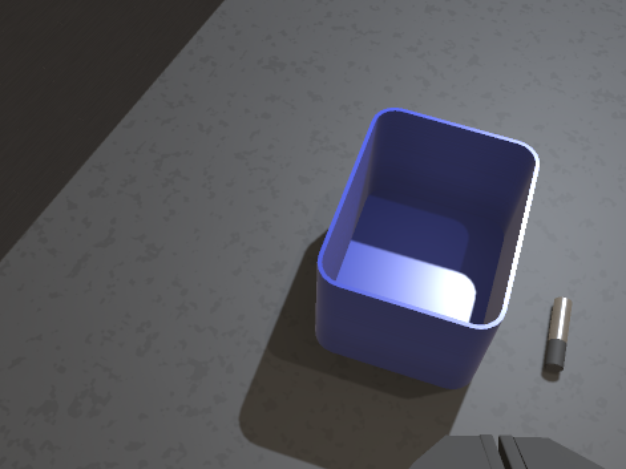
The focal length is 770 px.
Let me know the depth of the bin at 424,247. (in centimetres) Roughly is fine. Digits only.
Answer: 47
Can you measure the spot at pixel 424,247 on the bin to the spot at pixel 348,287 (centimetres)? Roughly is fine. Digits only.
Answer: 12
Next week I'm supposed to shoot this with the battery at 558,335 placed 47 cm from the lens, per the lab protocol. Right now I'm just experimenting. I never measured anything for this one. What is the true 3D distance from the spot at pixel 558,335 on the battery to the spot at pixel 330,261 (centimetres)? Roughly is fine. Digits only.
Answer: 14
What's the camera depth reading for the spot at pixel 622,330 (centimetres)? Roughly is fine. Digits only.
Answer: 45
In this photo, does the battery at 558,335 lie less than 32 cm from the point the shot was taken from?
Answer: no
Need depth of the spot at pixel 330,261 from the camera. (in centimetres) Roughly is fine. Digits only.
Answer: 41
